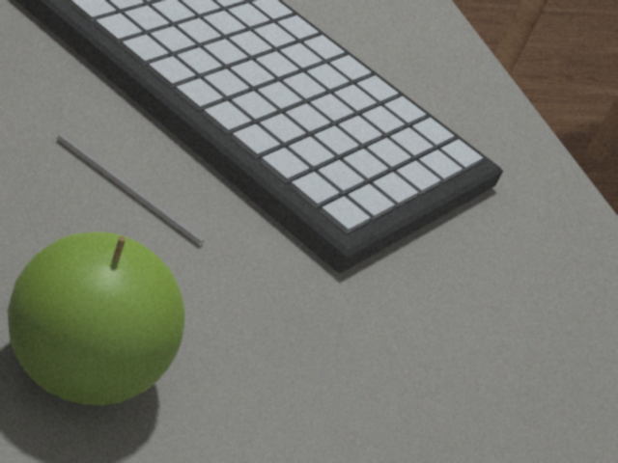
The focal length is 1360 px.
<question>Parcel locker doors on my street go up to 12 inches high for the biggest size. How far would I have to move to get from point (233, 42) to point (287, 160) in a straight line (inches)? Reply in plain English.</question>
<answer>I get 3.7 inches.</answer>
